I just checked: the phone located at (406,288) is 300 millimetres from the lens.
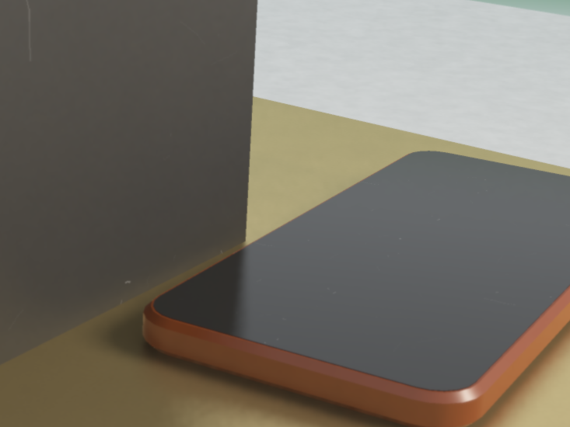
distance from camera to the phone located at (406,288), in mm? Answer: 300 millimetres
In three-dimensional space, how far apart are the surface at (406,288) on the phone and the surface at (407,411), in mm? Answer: approximately 51 millimetres
